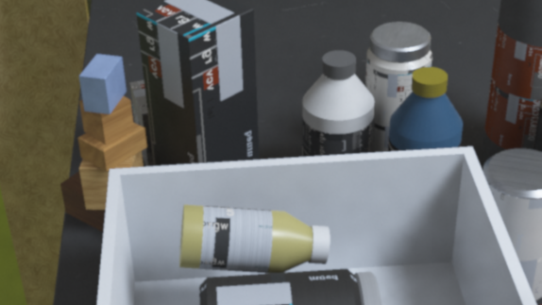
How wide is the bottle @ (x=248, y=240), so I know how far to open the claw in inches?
1.9
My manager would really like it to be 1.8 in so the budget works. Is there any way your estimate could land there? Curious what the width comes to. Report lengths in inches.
1.9
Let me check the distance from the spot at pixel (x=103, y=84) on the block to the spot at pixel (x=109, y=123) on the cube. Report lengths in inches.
1.7
